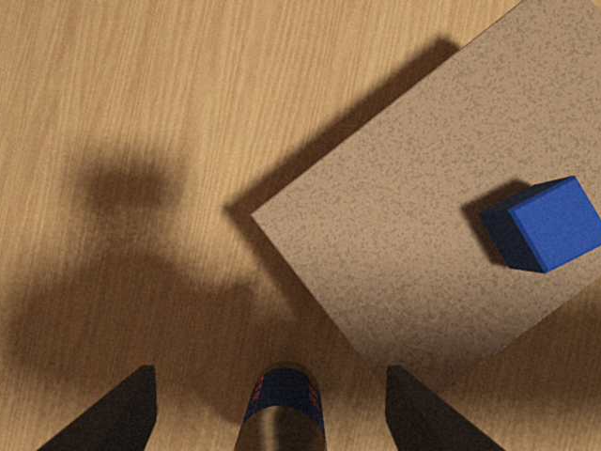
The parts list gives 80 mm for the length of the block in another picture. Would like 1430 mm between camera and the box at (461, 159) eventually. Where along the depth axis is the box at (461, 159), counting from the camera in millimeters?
190
